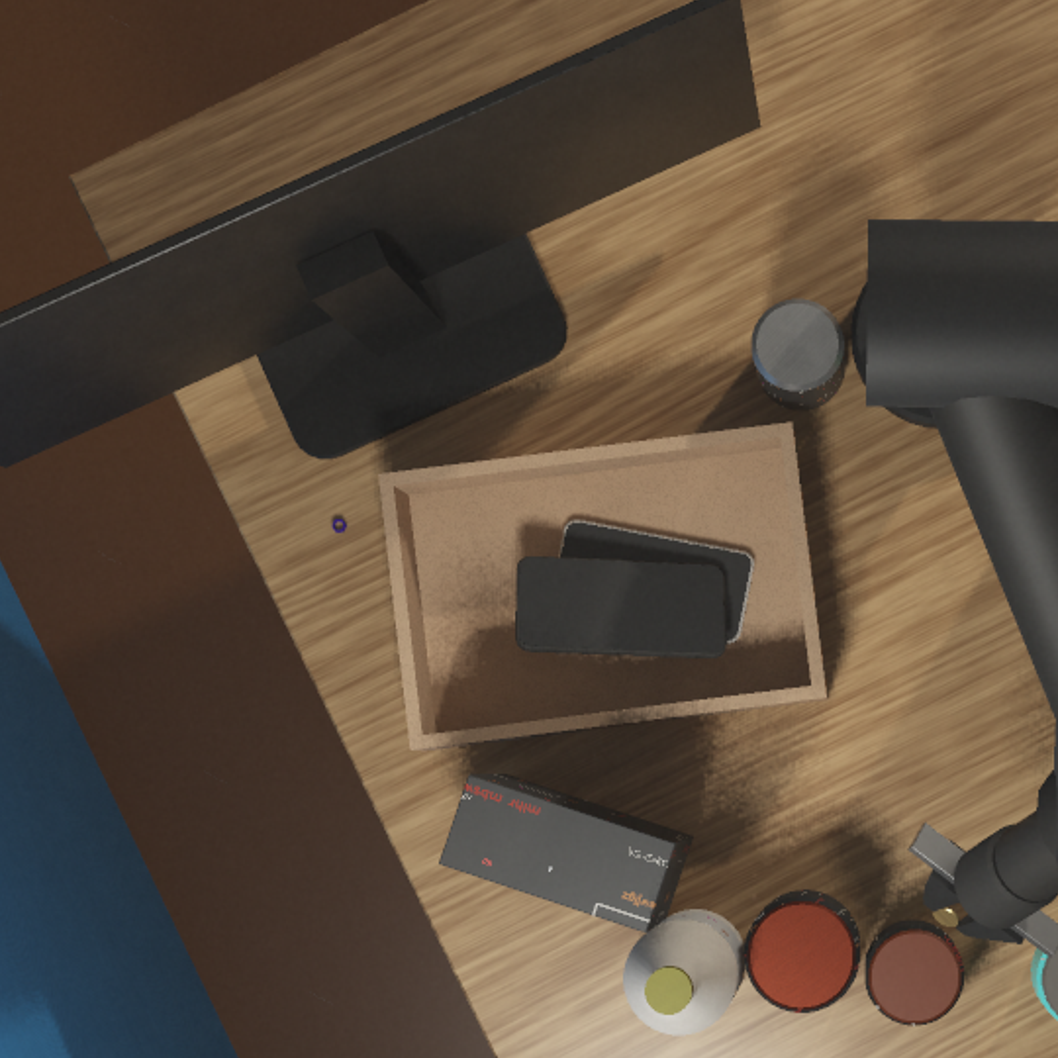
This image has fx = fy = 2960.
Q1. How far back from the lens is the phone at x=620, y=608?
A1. 215 centimeters

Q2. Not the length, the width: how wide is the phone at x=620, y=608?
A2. 7 centimeters

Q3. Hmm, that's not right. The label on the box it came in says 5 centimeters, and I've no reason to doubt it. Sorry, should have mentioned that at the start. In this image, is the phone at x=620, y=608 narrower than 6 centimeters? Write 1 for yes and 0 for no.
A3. 1

